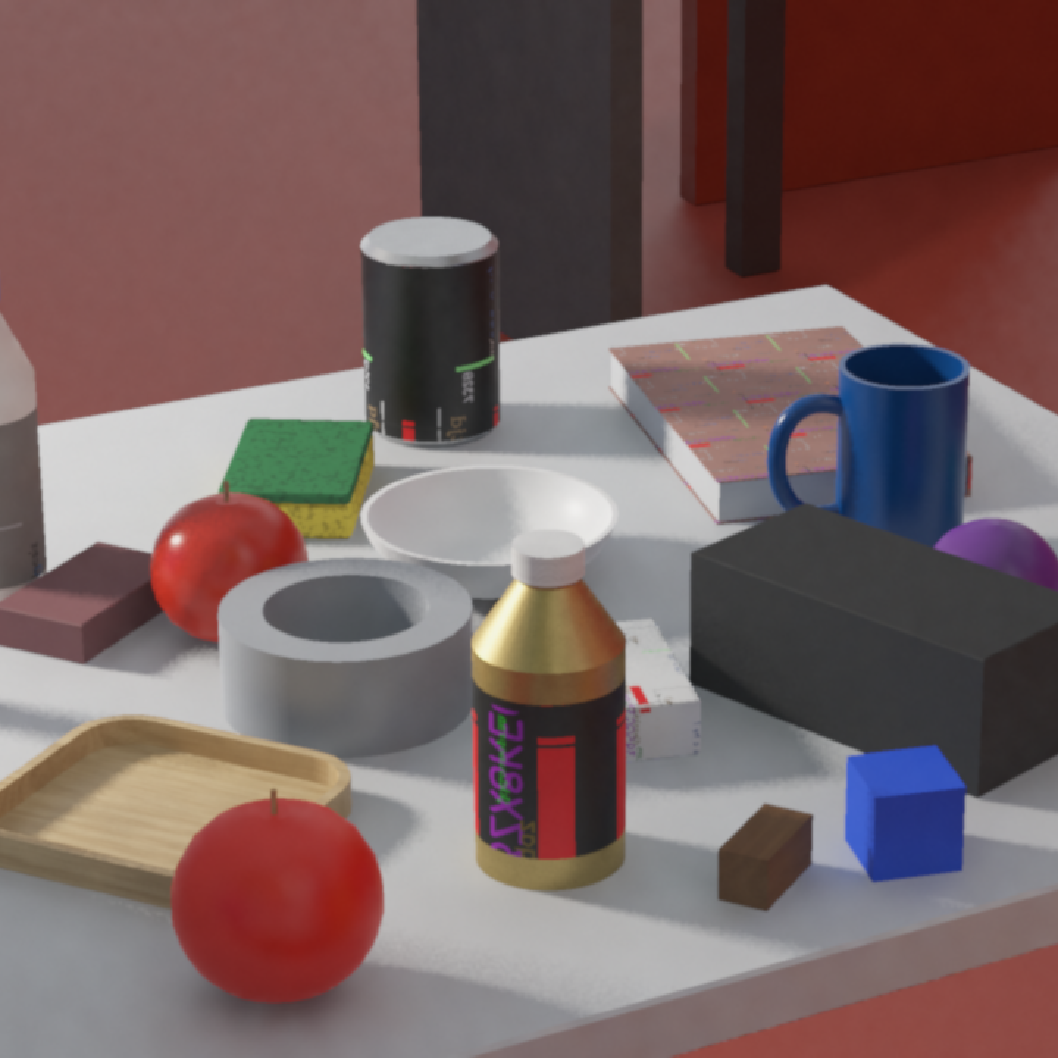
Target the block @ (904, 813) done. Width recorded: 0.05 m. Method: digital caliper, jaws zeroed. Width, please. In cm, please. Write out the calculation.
Actual size = 5.0 cm (as stated)
There's nothing to calculate: the width is 5.0 cm.
